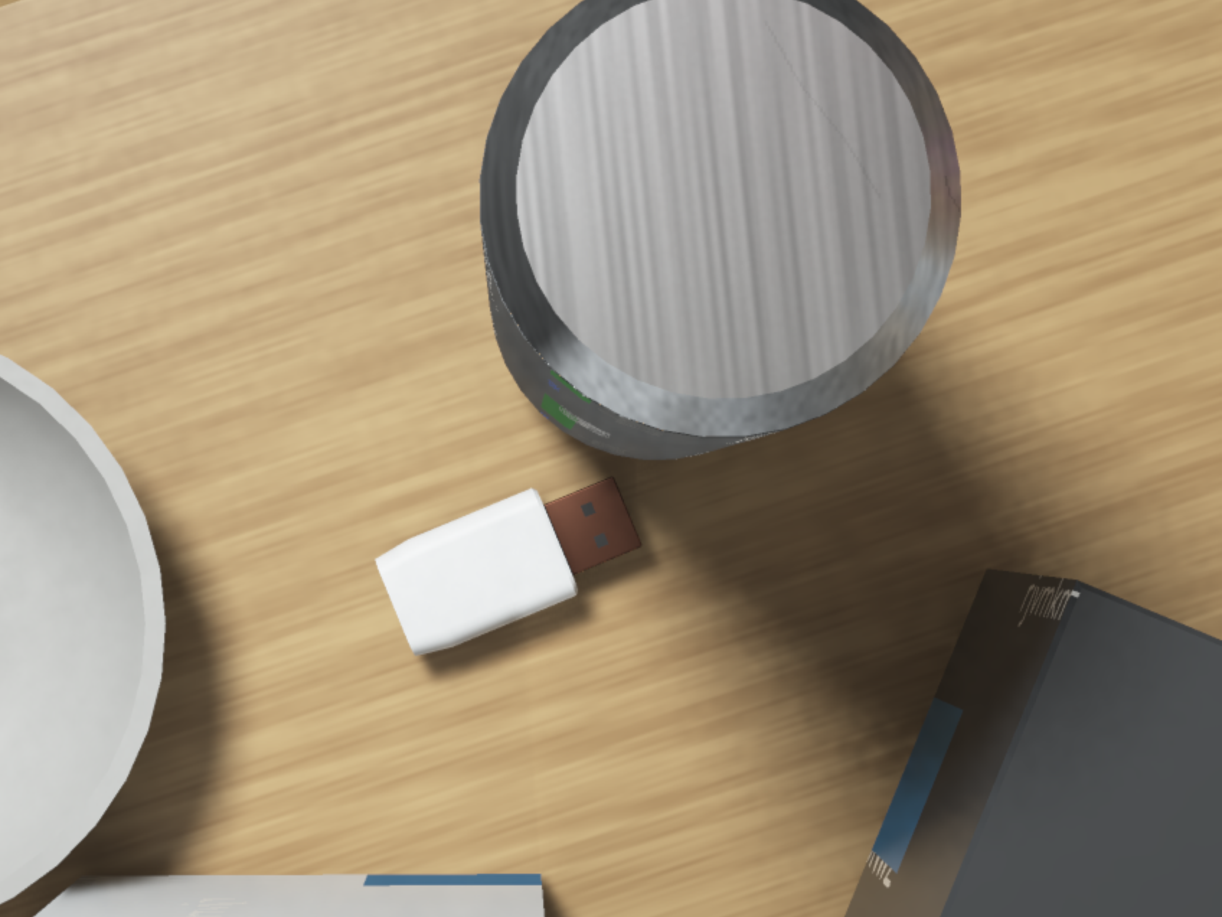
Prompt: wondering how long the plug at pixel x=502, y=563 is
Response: About 0.039 m, I think.

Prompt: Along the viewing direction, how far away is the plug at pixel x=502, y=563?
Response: Looks like 0.399 m.

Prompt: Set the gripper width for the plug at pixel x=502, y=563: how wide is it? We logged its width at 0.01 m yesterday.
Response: No need to estimate: it's 0.01 m.

